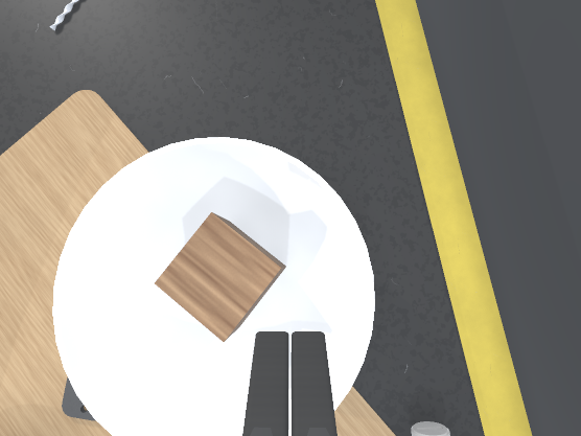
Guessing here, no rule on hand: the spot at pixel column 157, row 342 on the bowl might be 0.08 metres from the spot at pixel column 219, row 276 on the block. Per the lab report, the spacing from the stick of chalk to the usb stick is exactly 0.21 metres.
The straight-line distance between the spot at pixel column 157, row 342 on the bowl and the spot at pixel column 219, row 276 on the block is 0.07 metres.
